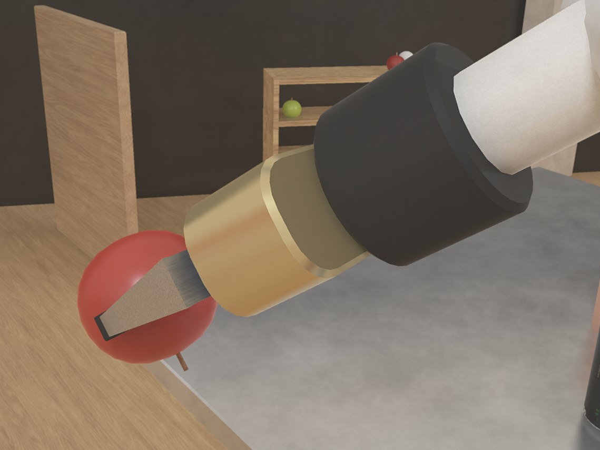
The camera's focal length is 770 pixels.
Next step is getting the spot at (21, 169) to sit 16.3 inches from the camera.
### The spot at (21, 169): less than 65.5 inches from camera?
no

